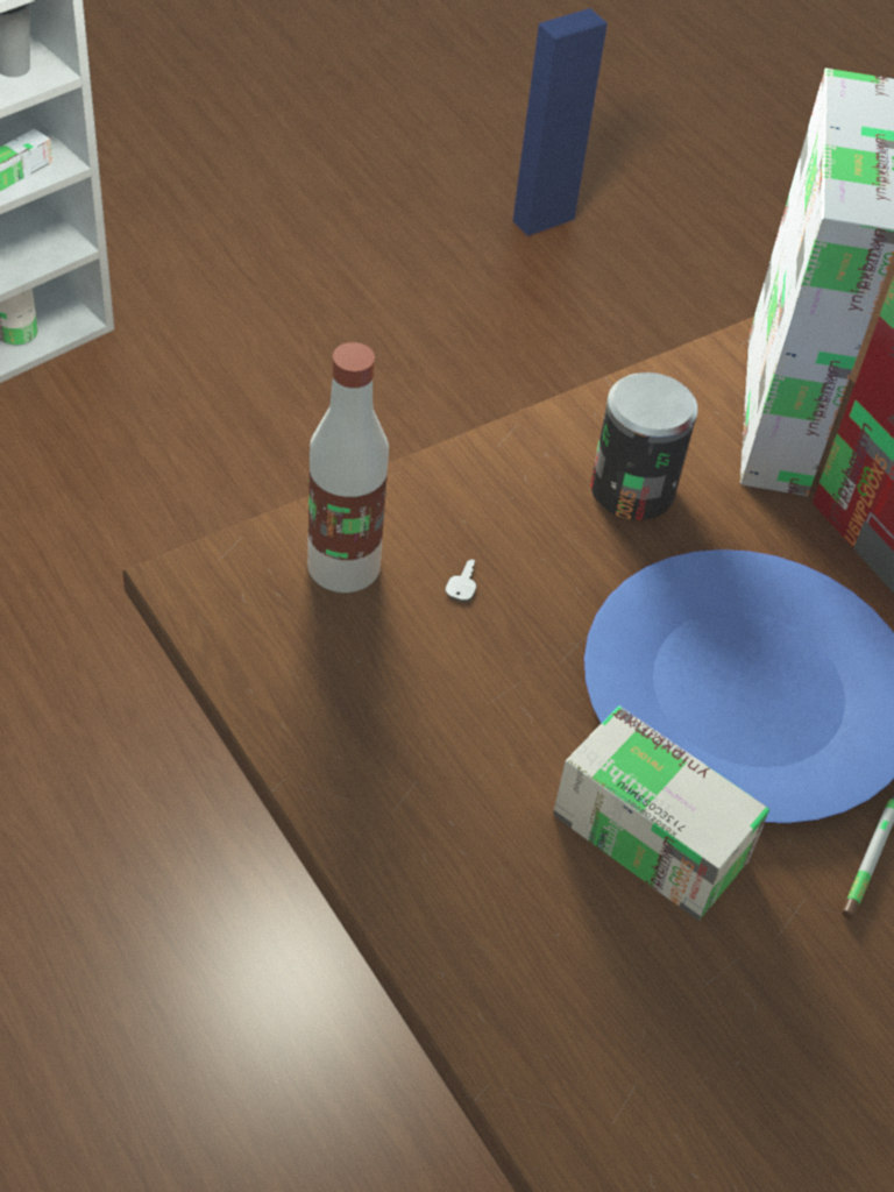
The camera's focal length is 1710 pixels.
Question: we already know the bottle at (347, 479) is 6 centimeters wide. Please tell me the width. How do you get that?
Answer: Real size = 6.0 cm, as given
Answer: 6.0 cm
